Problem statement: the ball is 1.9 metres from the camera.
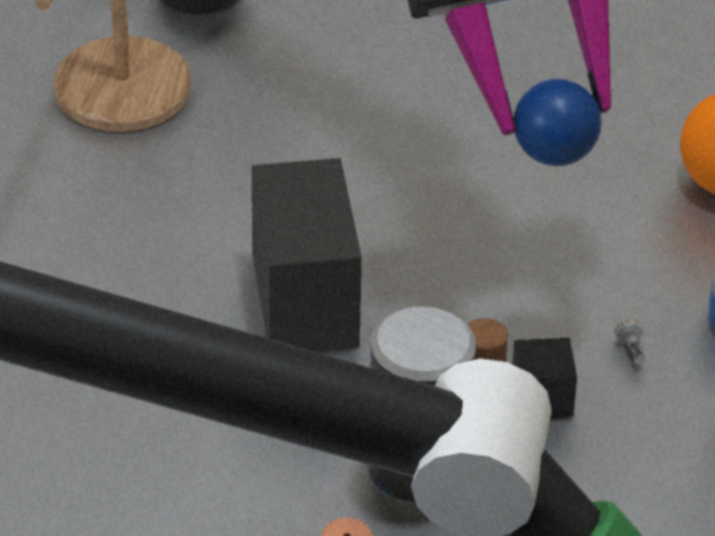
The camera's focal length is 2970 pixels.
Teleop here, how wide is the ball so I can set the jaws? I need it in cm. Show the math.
Distance from the camera = 190.0 cm (your figure)
Edges: (515, 122), (601, 122)
Apparent size = 601 - 515 = 86 px
Actual size = distance from the camera * apparent size / focal length = 190.0 * 86 / 2970 = 5.5 cm
